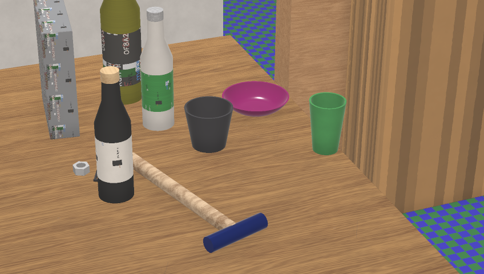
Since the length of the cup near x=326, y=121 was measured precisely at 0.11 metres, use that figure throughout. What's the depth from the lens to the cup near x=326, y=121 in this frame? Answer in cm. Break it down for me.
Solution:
Real size ≈ 11.0 cm (your figure)
Opposite edges: (327, 92), (327, 154)
Apparent size = 154 − 92 = 62 px
Focal length ≈ 1070 px
Distance from the camera = focal length × real size / apparent size = 1070 × 11.0 / 62 = 189.8 cm
